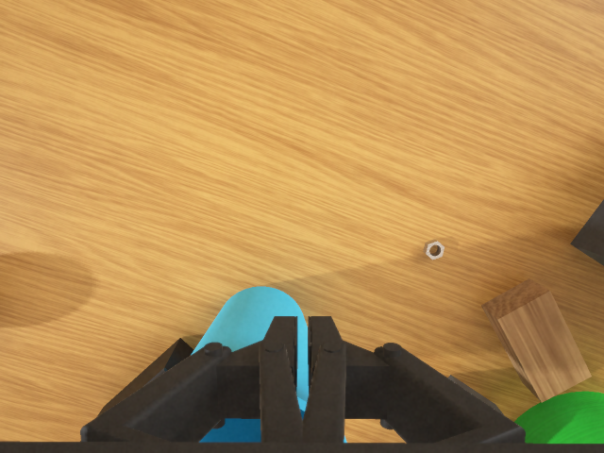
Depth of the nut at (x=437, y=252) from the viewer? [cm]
22.8

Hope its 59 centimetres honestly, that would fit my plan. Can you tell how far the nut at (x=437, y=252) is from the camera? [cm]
22.8

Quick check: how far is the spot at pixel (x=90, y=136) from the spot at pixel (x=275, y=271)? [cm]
12.1

